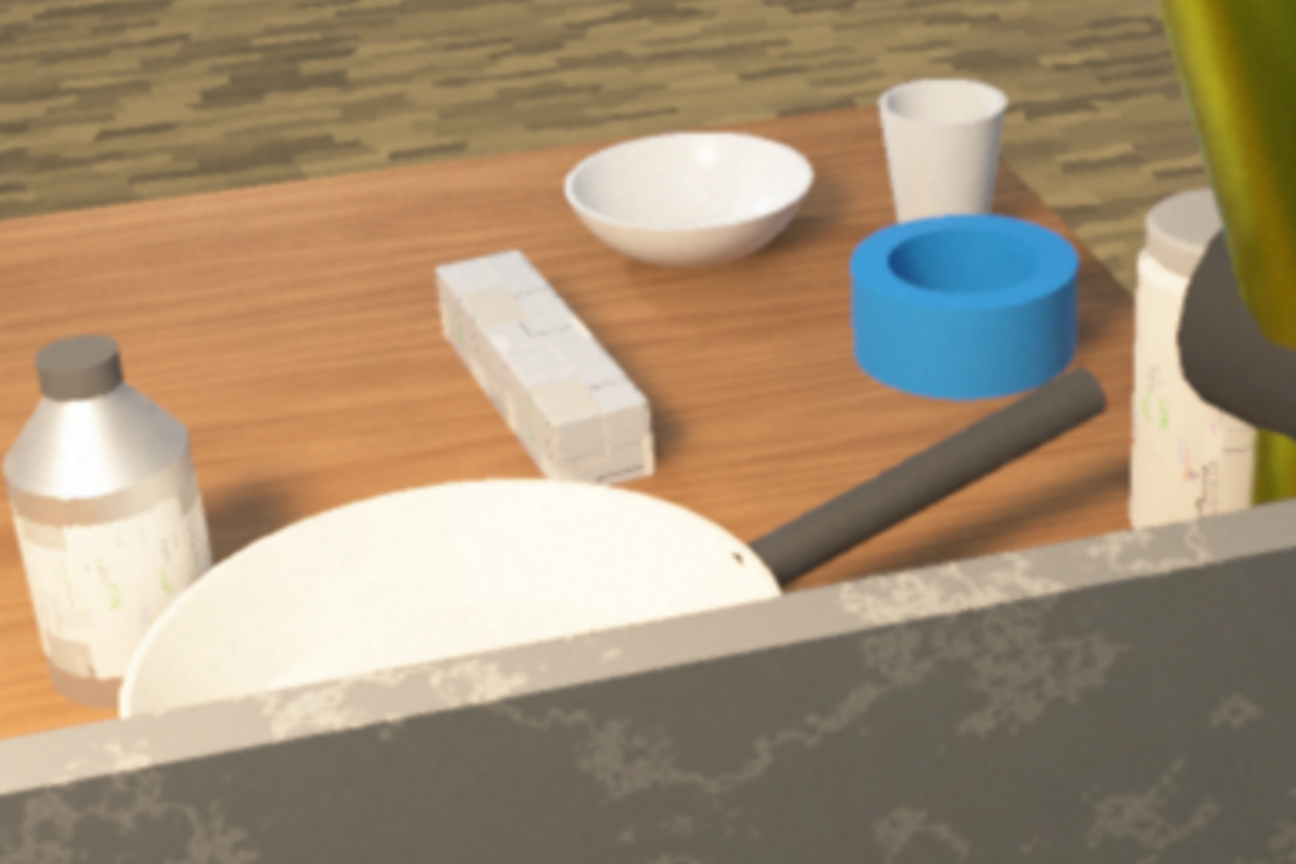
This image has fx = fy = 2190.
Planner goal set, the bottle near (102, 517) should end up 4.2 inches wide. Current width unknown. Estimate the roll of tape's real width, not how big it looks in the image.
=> around 4.2 inches
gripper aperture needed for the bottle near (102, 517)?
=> around 2.5 inches
